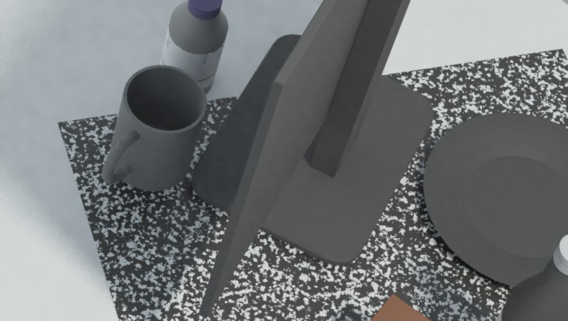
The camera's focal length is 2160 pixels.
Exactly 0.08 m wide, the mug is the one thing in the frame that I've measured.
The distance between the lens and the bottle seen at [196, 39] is 2.14 m.
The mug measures 0.08 m across.
